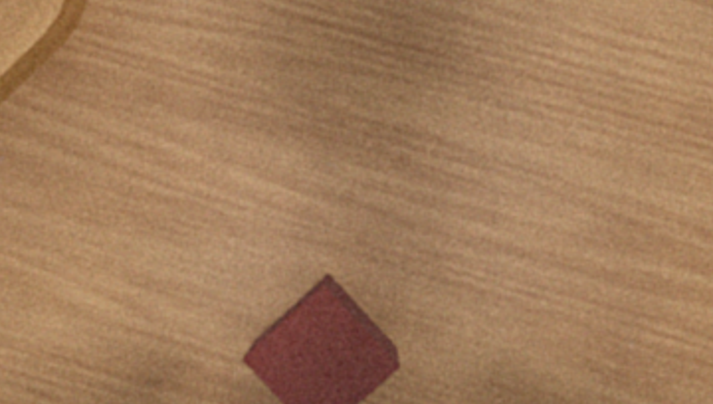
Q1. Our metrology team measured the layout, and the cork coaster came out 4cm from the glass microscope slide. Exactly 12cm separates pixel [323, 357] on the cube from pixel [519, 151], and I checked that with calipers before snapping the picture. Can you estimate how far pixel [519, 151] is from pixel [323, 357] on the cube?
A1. 12cm

